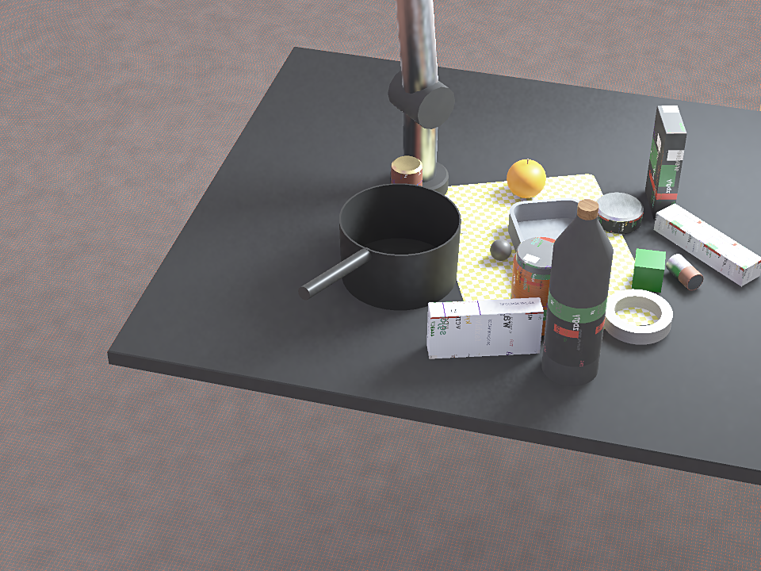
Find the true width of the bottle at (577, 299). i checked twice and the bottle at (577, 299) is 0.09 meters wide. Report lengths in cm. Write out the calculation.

True span = 9.0 cm (your figure)
No estimate is needed, so the answer is 9.0 cm.
